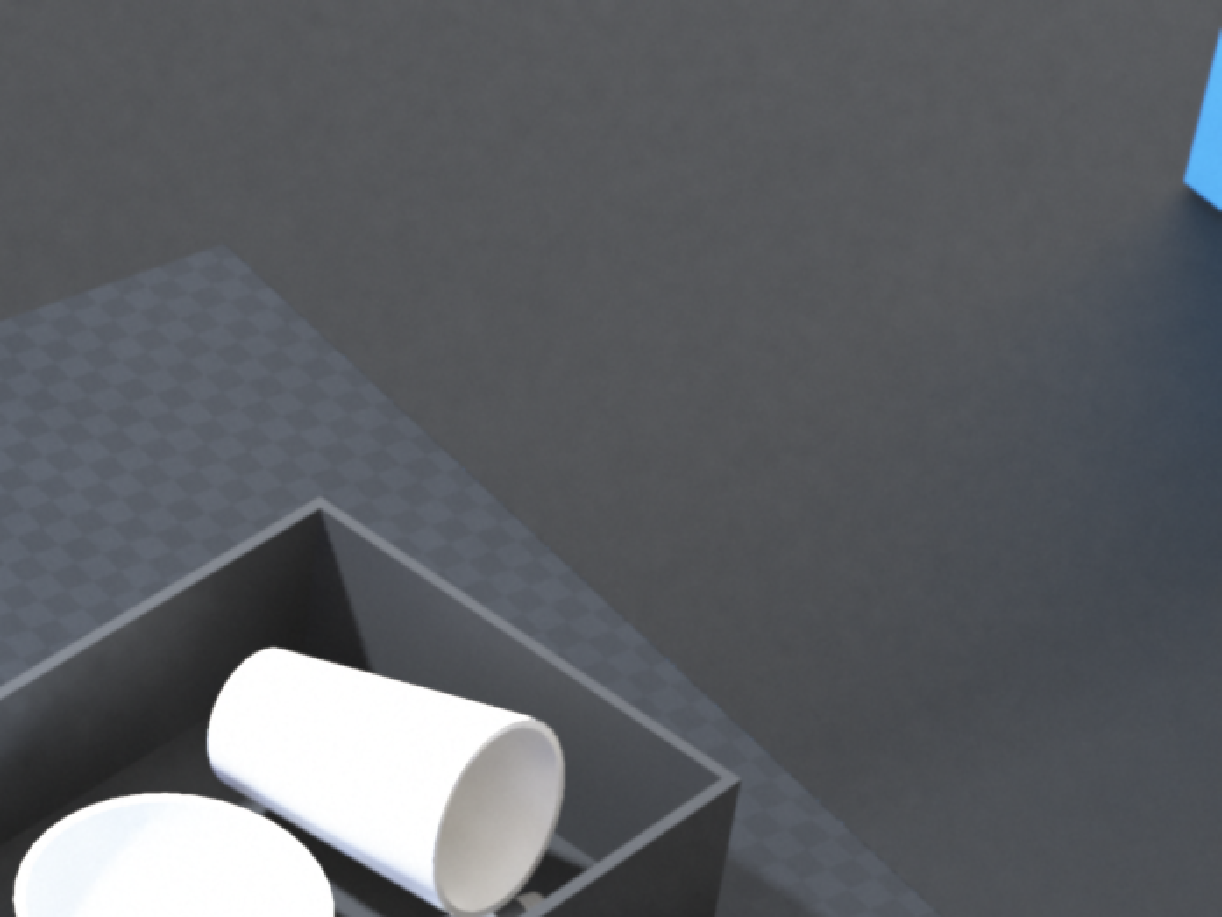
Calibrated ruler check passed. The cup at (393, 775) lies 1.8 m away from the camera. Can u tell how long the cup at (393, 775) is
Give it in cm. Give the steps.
Distance = 180.0 cm (as stated)
Edge pixels: (210, 740), (551, 833)
Span in the image = √((551 − 210)² + (833 − 740)²) = 353 px
Focal length ≈ 5180 px
Physical span = distance × span in the image ÷ focal length = 180.0 × 353 ÷ 5180 = 12.3 cm
